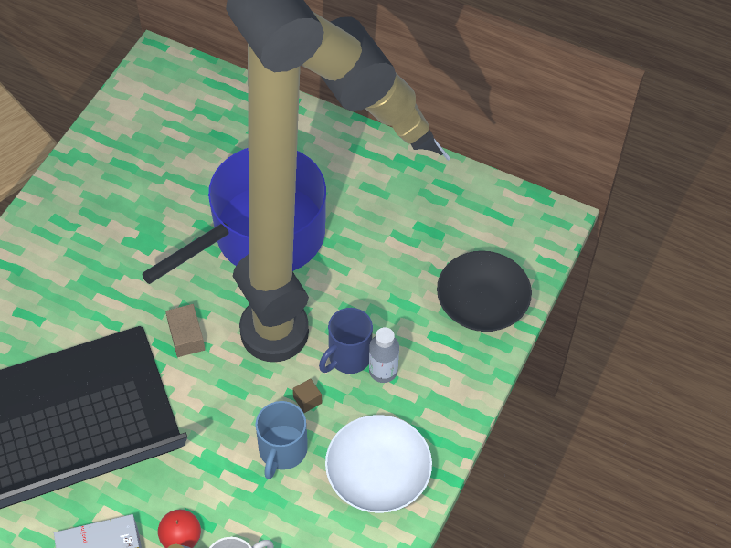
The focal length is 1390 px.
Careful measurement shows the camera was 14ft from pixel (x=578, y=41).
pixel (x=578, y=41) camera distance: 14ft
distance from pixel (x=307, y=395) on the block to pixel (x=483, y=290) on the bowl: 1.4ft
